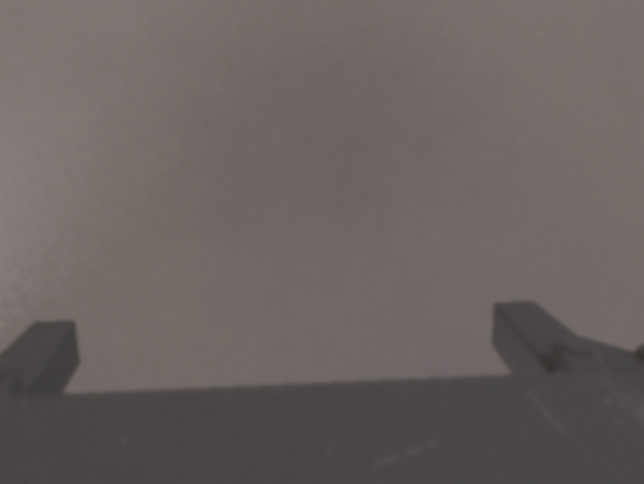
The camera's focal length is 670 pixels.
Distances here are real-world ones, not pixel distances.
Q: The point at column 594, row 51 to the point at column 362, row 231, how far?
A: Around 9.6 centimetres, point to point.
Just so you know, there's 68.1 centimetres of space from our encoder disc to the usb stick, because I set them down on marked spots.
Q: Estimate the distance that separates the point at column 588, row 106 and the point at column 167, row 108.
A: Close to 14 centimetres.
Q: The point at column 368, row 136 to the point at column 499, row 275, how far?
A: About 7 centimetres, straight-line.
